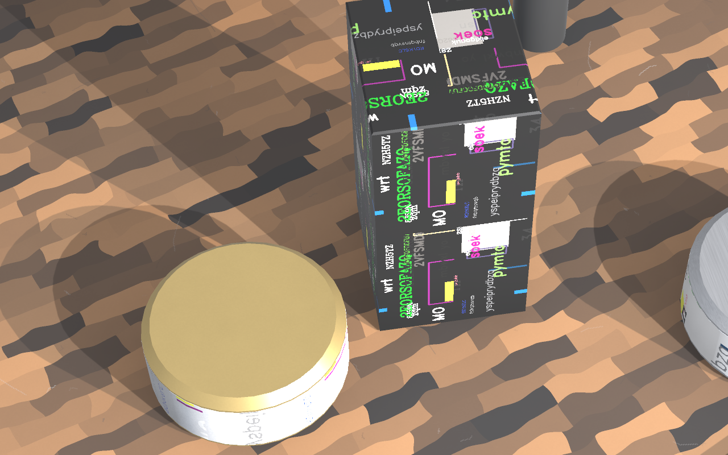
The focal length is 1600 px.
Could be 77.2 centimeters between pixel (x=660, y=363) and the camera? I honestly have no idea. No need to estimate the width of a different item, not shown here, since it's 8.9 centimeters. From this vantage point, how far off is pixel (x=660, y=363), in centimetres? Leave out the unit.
67.9

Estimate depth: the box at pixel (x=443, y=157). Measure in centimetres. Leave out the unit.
60.8

